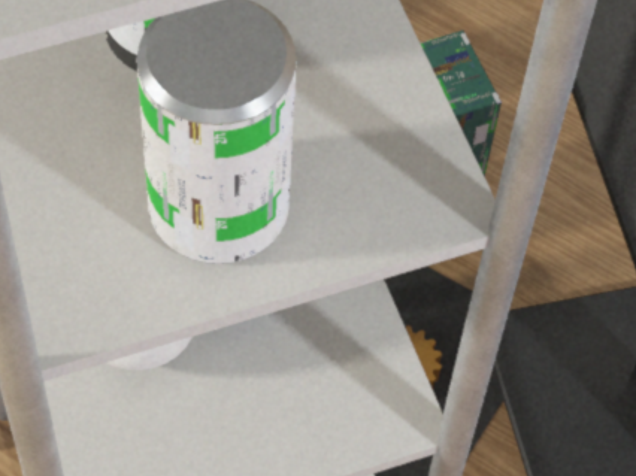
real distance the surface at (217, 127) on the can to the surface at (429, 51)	565 mm
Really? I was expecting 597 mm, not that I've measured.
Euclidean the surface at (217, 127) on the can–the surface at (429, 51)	565 mm
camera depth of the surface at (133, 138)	867 mm
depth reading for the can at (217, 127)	733 mm
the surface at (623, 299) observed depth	1386 mm
